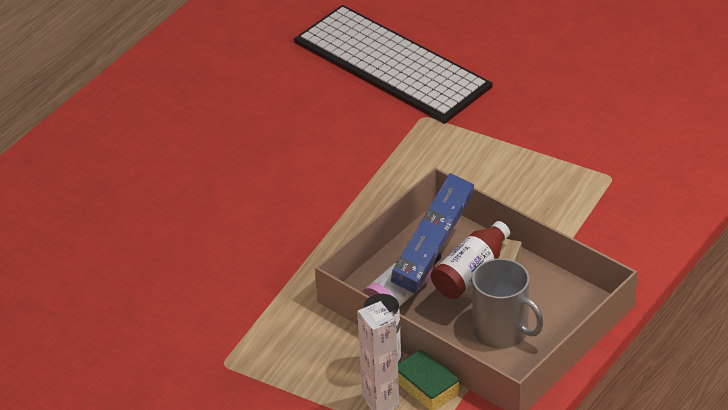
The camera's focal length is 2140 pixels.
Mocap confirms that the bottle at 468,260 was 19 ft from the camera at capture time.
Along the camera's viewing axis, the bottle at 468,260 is 19 ft out.
